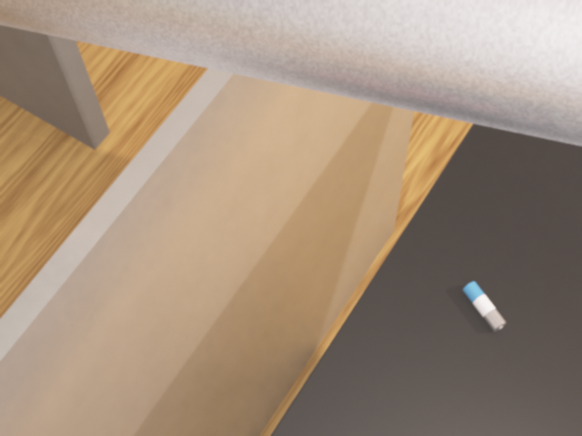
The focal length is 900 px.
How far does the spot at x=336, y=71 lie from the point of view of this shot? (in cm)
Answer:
Close to 28.3 centimetres.
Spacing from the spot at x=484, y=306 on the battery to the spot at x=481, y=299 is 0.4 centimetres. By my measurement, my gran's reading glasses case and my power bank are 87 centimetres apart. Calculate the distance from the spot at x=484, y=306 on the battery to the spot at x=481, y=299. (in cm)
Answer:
It comes to 0.4 centimetres.
